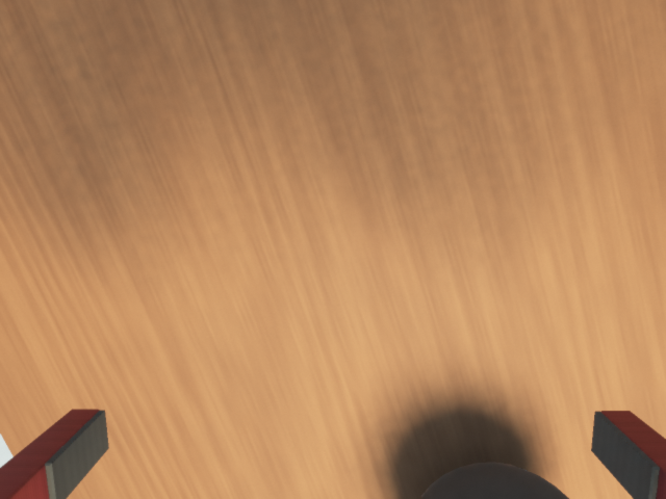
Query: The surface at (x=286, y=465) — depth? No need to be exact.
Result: Approximately 19 cm.
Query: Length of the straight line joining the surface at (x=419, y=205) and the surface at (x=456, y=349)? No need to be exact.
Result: I get 6 cm.
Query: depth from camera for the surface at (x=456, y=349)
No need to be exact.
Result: Roughly 17 cm.
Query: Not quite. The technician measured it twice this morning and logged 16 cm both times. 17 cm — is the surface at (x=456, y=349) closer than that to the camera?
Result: Yes
